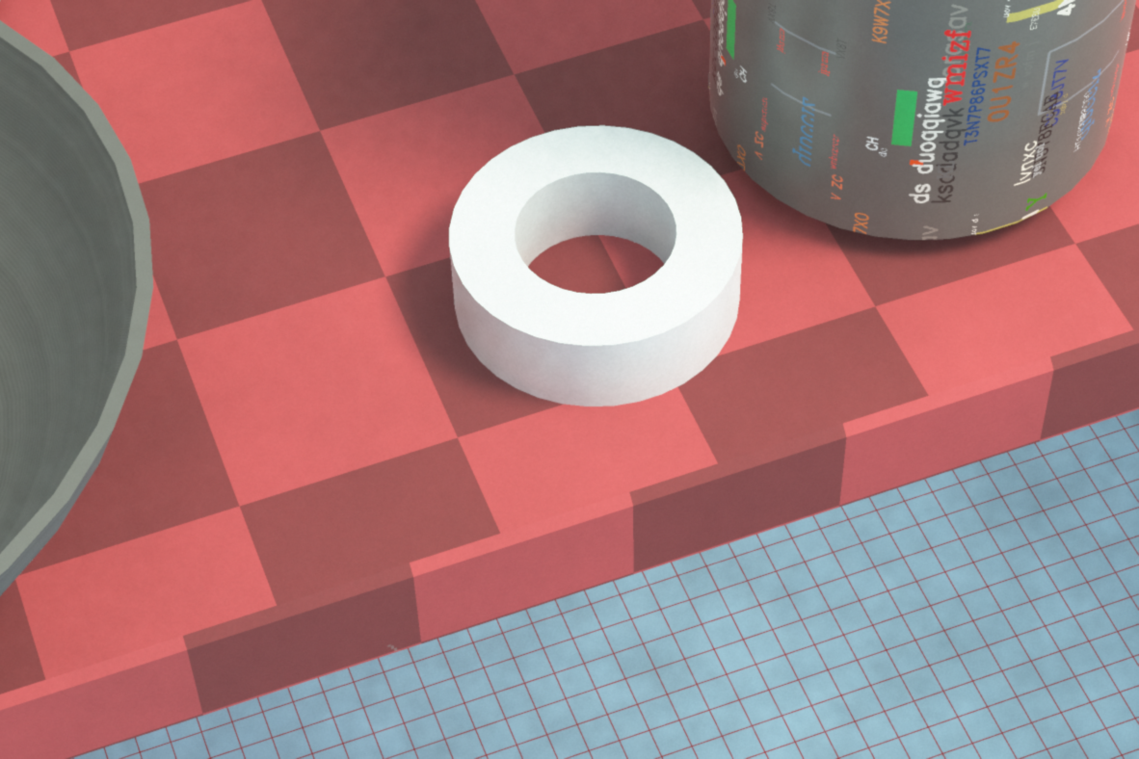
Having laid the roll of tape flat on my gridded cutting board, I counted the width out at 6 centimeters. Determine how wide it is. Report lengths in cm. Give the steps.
True size = 6.0 cm (your figure)
So the width is 6.0 cm.
